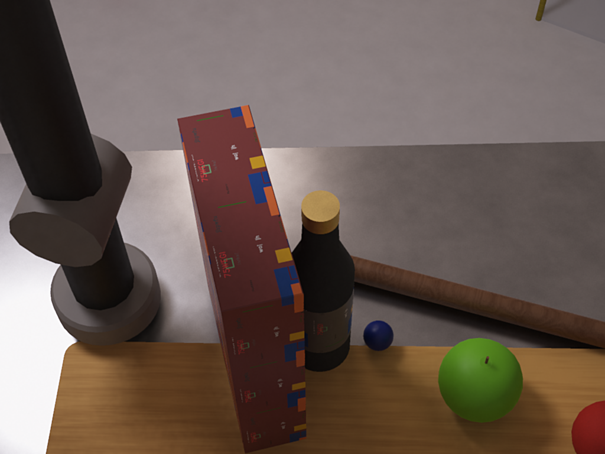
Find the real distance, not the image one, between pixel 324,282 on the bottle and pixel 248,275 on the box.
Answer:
Around 13.5 cm
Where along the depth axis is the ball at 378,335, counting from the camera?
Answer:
Around 88.6 cm
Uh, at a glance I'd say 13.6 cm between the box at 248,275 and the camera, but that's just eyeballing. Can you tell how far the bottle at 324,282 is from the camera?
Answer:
Around 77.2 cm
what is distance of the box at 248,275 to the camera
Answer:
Around 65 cm
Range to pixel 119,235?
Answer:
Around 84.6 cm
